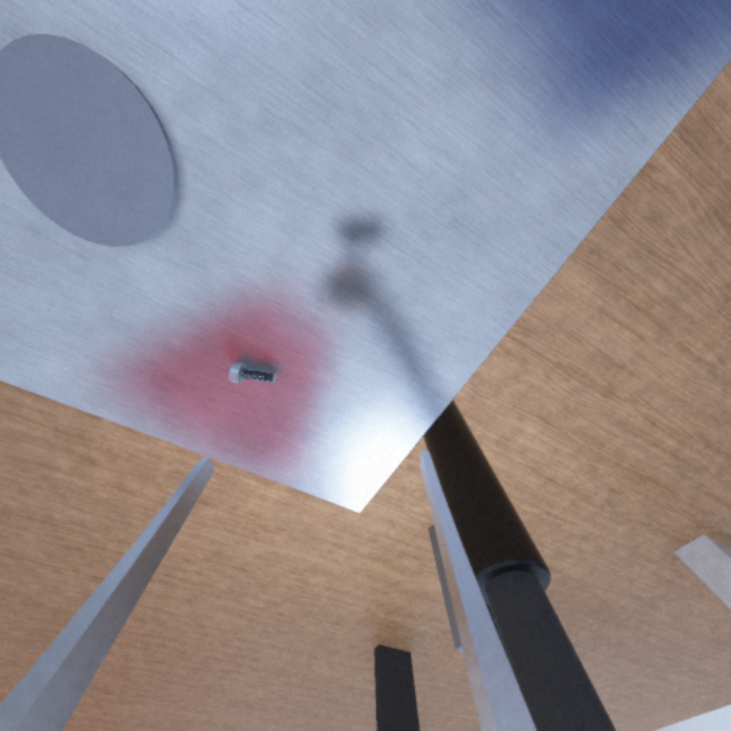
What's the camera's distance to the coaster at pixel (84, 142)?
Around 0.146 m

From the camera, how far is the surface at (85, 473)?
Around 1.065 m

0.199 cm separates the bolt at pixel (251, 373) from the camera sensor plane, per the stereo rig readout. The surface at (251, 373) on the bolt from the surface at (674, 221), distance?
Around 1.099 m

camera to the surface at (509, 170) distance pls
Around 0.157 m

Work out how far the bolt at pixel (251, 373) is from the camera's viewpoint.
It looks closer to 0.199 m, so I'd double-check that 0.199 cm.

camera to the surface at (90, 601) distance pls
Around 0.053 m

